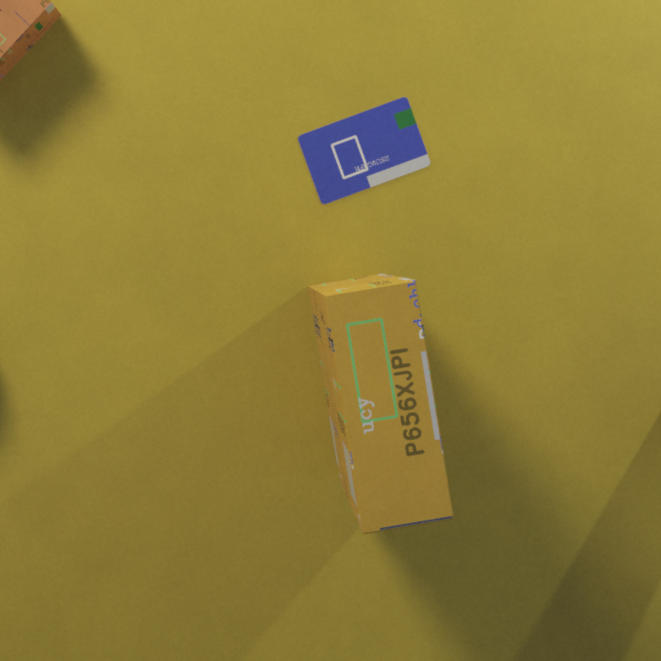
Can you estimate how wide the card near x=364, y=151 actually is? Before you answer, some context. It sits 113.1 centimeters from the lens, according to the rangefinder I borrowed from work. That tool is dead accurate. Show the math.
Depth ~ 113.1 cm (as stated)
Edges: (351, 116), (376, 185)
Apparent size = sqrt((376 - 351)**2 + (185 - 116)**2) = 73 px
Focal length ~ 1530 px
Real size = depth * apparent size / focal length = 113.1 * 73 / 1530 = 5.4 cm
